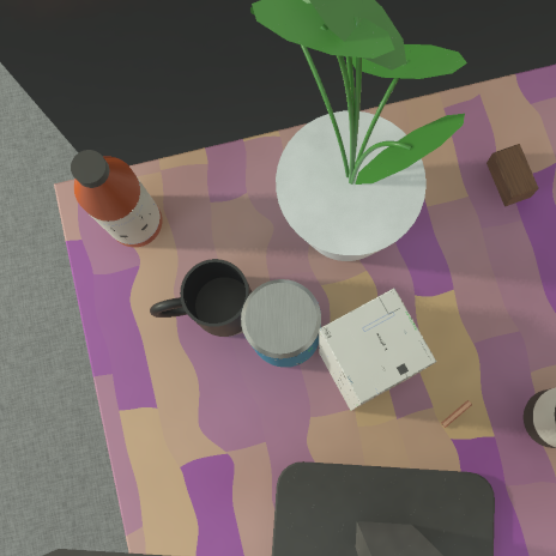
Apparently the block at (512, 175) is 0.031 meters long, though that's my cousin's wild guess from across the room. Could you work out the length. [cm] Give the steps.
Distance ≈ 85.9 cm
Endpoints: (502, 150), (522, 199)
Size in pixels = sqrt((522 - 502)^2 + (199 - 150)^2) = 53 px
Focal length ≈ 820 px
True size = distance * size in pixels / focal length = 85.9 * 53 / 820 = 5.6 cm
